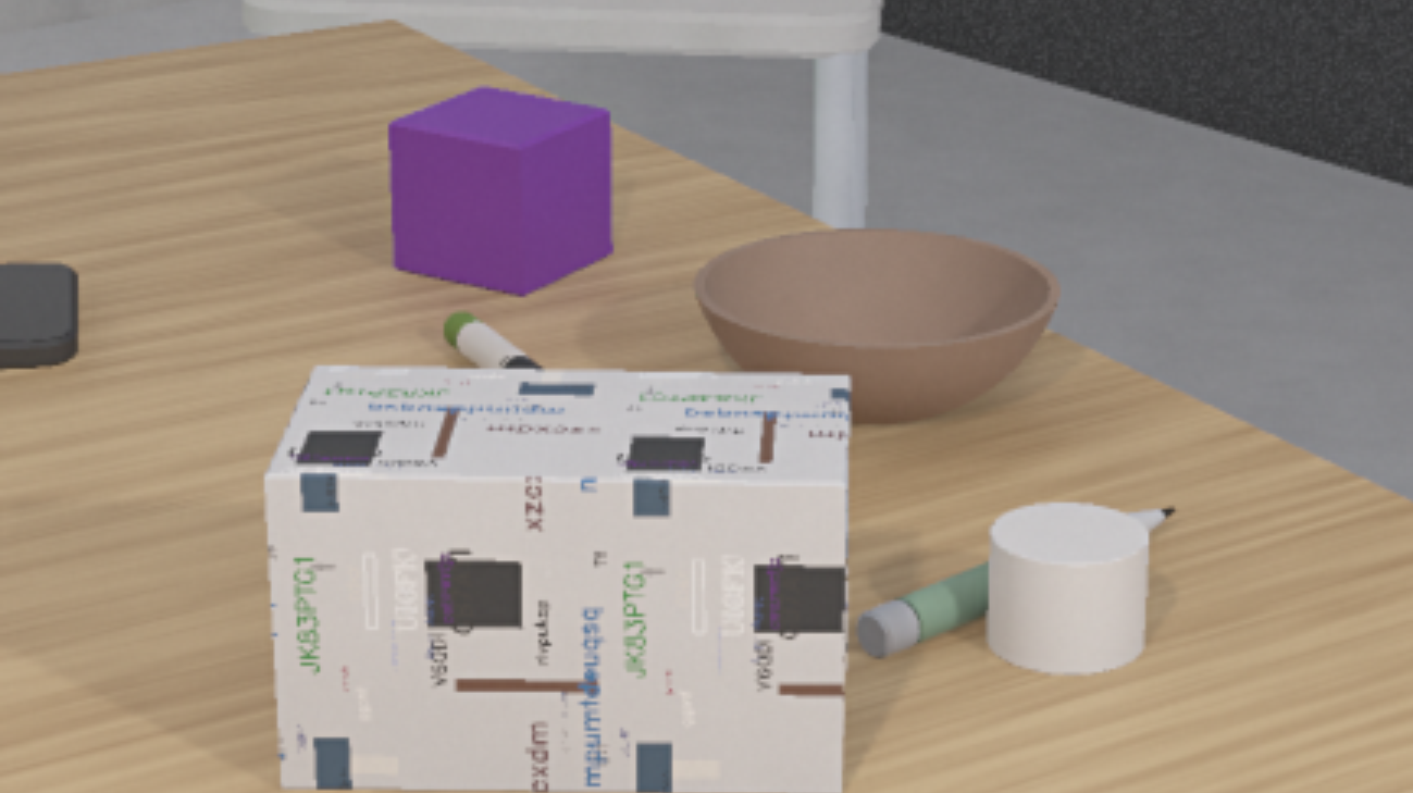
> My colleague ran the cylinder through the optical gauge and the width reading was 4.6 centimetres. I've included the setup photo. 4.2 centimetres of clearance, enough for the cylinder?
nope
